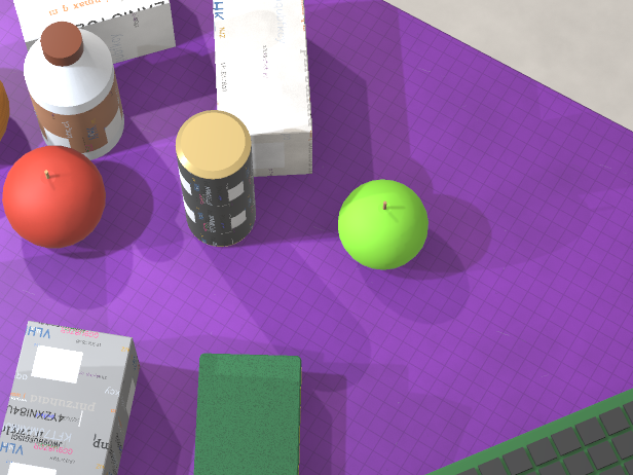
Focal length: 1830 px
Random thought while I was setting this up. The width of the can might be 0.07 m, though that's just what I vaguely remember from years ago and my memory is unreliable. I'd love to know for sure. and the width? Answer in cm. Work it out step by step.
Distance ≈ 129.3 cm
Edge pixels: (181, 180), (252, 175)
Span in the image = sqrt((252 - 181)^2 + (180 - 175)^2) = 71 px
True span = distance * span in the image / focal length = 129.3 * 71 / 1830 = 5.0 cm
